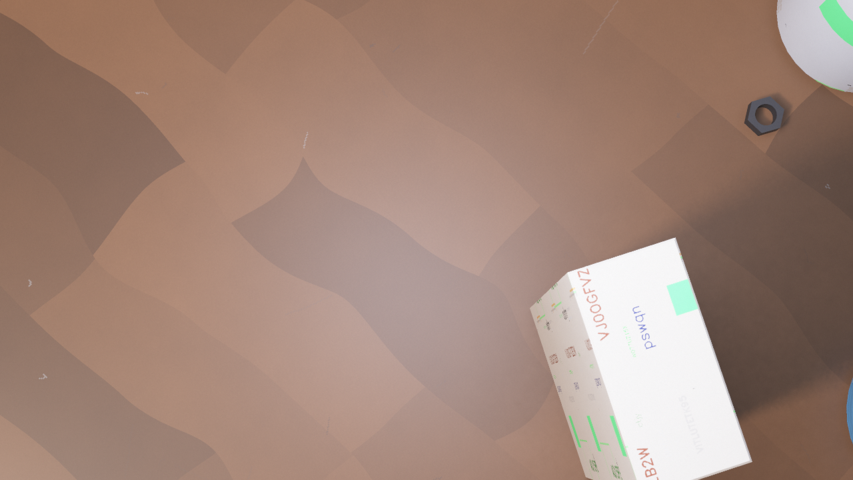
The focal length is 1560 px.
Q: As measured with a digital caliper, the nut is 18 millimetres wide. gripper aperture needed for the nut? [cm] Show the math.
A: True size ≈ 1.8 cm, as given
No estimate is needed, so the answer is 1.8 cm.
